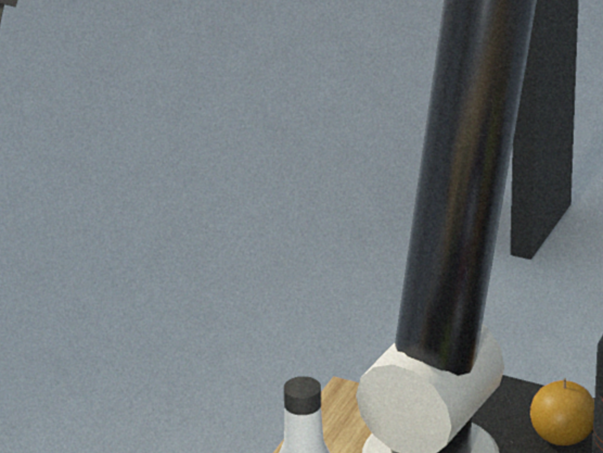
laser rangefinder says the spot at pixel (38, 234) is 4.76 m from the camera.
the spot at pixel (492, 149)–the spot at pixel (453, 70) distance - 0.1 m
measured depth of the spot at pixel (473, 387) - 2.67 m
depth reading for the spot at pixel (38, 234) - 4.76 m
